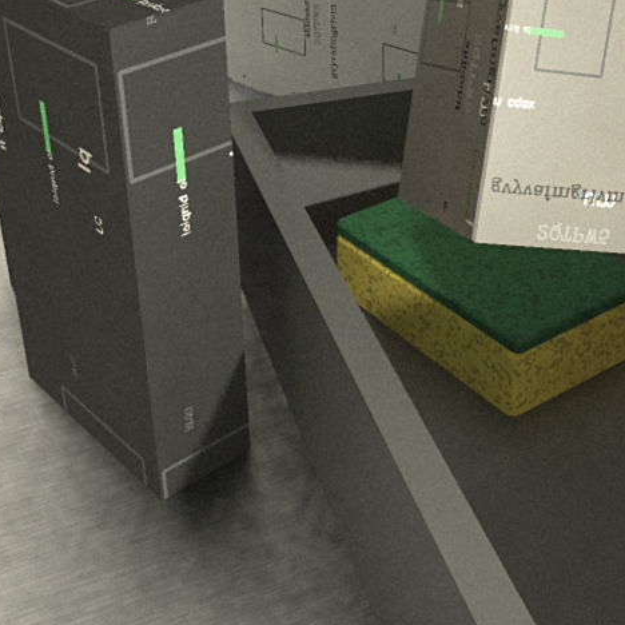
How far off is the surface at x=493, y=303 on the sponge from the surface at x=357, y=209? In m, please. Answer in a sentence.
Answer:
In the real scene, the surface at x=493, y=303 on the sponge and the surface at x=357, y=209 are separated by 0.11 m, point to point.
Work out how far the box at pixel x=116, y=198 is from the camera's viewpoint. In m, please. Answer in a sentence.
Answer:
The box at pixel x=116, y=198 sits 0.34 m from the camera.
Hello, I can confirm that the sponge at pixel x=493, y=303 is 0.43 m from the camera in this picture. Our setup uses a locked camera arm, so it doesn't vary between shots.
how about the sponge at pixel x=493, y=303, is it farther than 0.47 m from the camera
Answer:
no
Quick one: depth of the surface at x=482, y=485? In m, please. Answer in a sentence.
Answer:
The scene depth at the surface at x=482, y=485 is 0.4 m.
